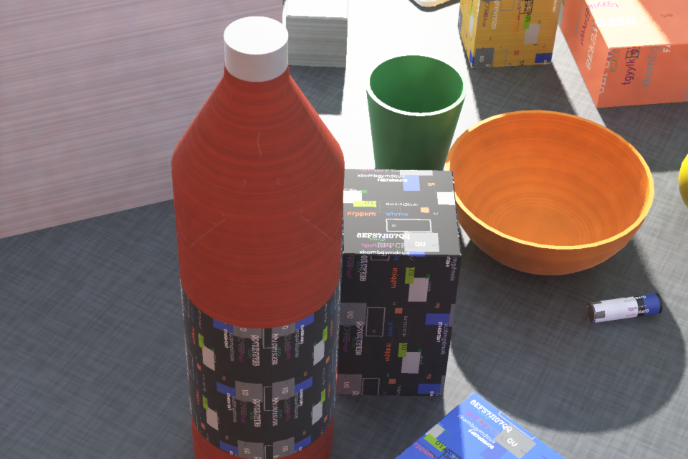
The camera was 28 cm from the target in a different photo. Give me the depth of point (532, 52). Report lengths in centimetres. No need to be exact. 111
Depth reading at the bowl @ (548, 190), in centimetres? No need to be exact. 100
